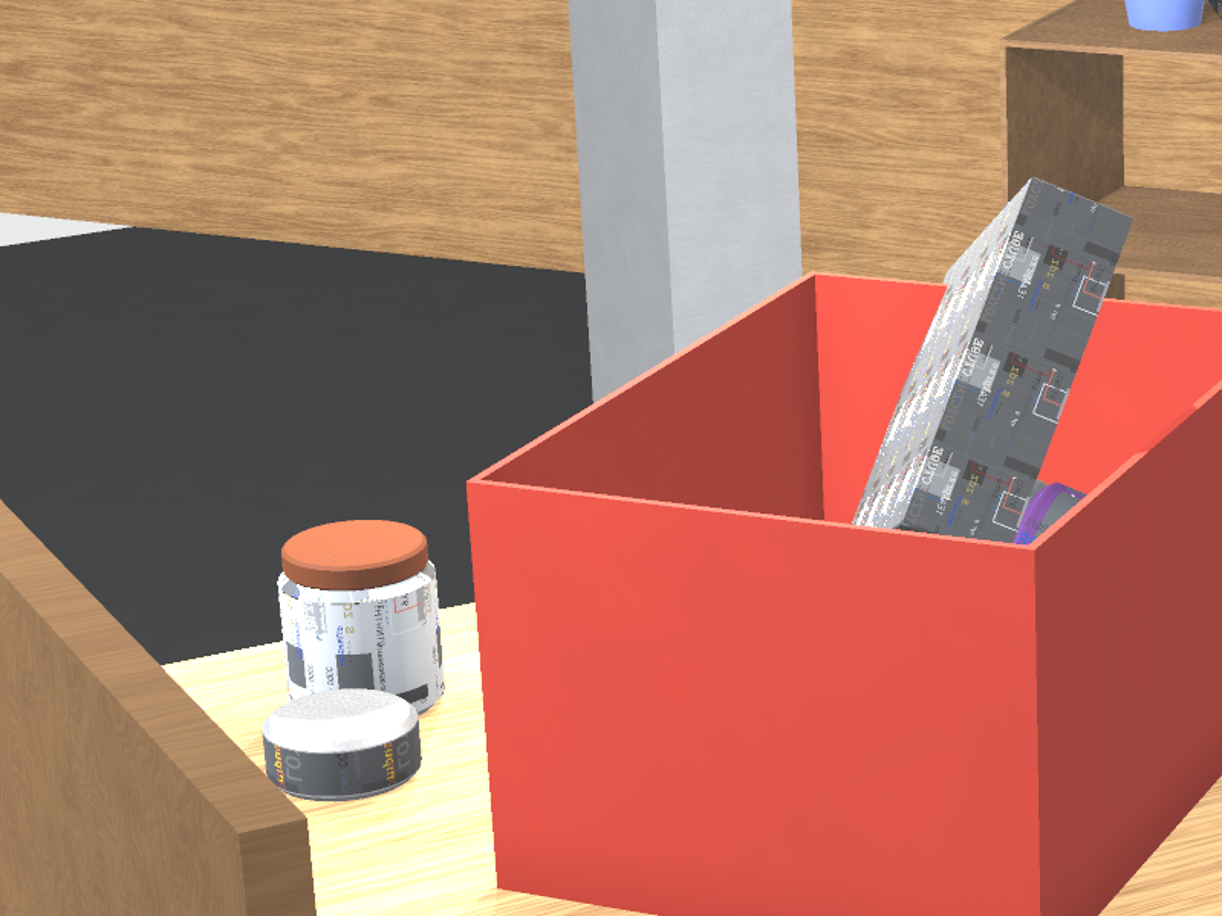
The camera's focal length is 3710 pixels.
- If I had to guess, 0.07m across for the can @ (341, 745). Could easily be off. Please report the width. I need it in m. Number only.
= 0.08
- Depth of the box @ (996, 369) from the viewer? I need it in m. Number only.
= 1.88
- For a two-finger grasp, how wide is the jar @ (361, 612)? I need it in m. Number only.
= 0.09
